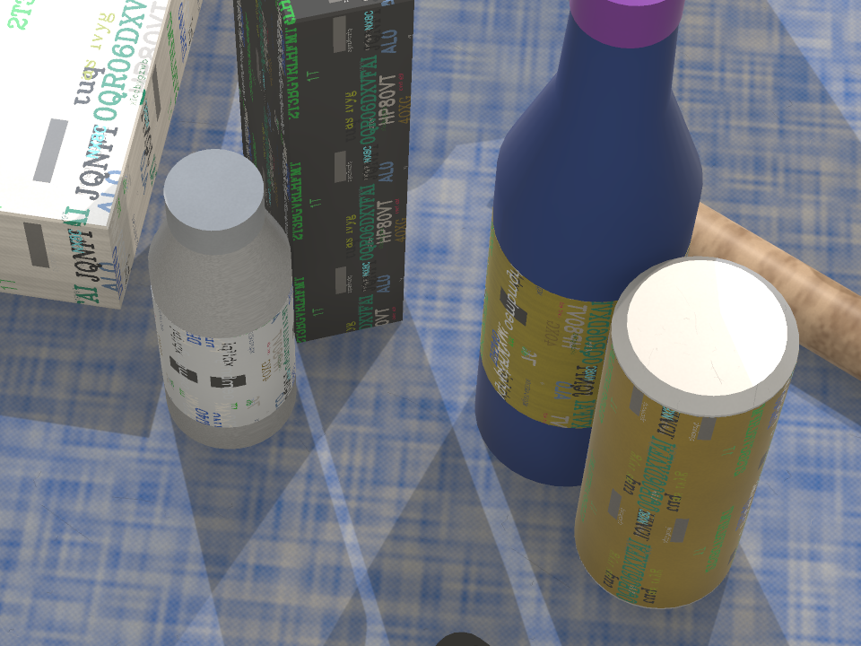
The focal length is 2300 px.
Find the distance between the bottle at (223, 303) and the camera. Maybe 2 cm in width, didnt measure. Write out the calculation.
Real span ~ 4.4 cm
Opposite edges: (153, 302), (292, 295)
Span in the image = sqrt((292 - 153)**2 + (302 - 295)**2) = 139 px
Distance from the camera = focal length * real span / span in the image = 2300 * 4.4 / 139 = 72.8 cm
